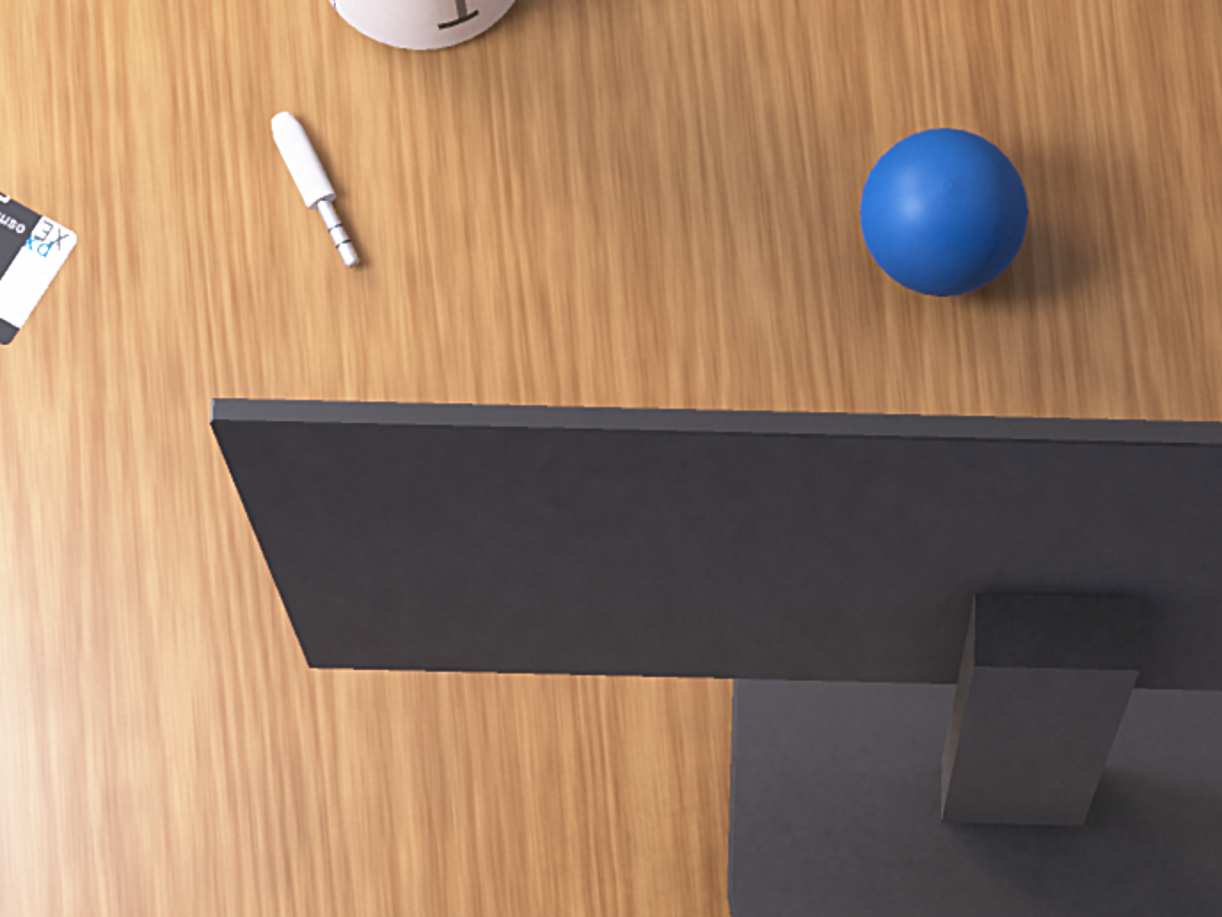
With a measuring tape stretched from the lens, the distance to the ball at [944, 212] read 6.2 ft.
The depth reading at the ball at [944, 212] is 6.2 ft.
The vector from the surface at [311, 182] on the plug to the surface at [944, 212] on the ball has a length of 0.9 ft.
